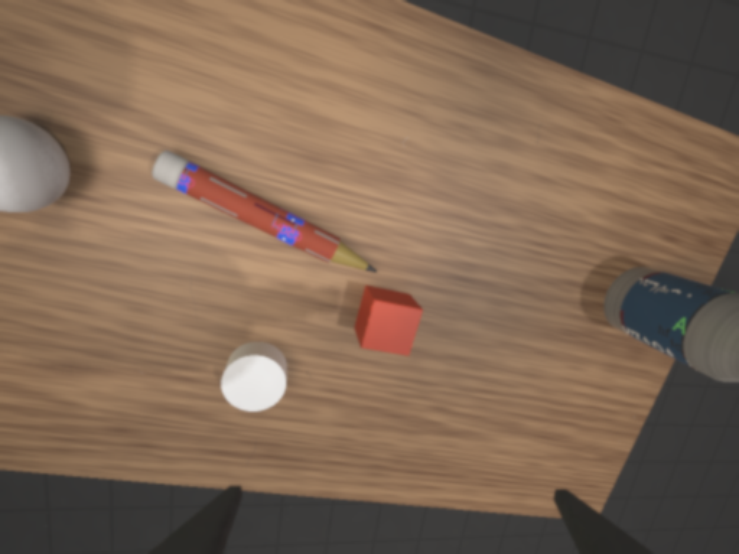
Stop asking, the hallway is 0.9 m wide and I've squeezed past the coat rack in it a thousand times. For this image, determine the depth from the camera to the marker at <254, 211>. Approximately 0.206 m.
